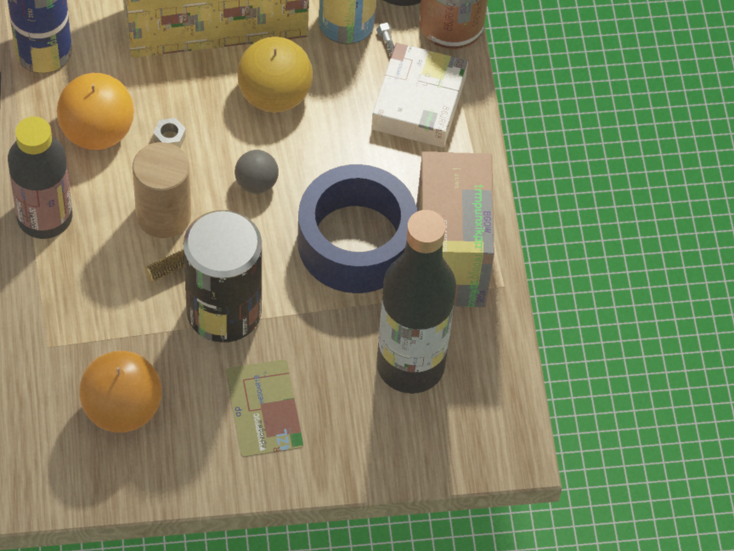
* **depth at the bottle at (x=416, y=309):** 2.05 meters.
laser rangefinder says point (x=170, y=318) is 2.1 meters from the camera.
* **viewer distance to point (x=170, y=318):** 2.1 meters.
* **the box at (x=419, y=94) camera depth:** 2.19 meters.
